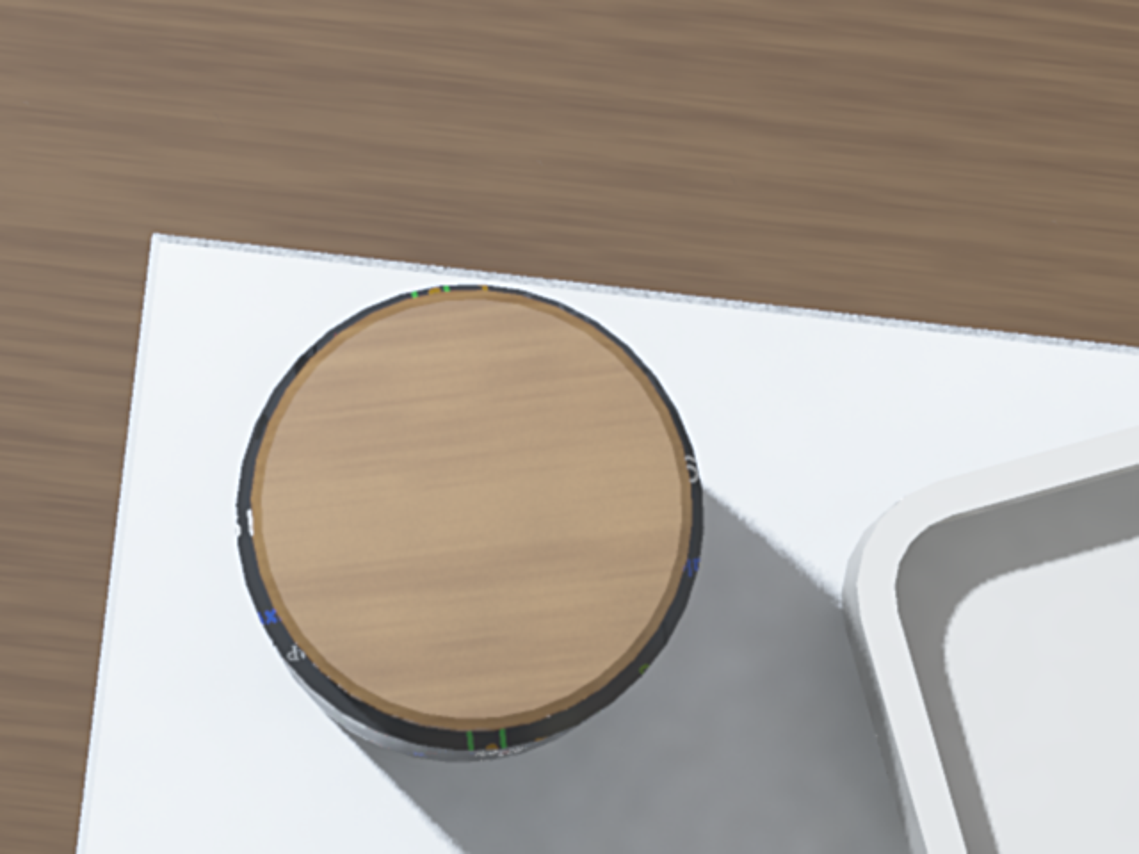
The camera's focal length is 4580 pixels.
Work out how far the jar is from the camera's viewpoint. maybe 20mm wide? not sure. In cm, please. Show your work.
Physical span ≈ 8.8 cm
Endpoints: (270, 642), (665, 395)
Span in the image = sqrt((665 - 270)^2 + (642 - 395)^2) = 466 px
Depth = focal length * physical span / span in the image = 4580 * 8.8 / 466 = 86.5 cm
